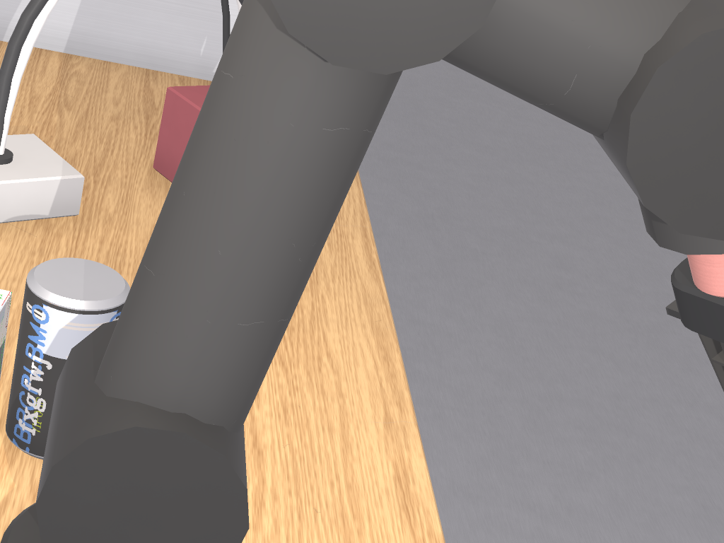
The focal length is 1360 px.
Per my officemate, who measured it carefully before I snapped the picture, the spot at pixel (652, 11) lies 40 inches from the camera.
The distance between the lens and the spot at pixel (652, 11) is 40 inches.
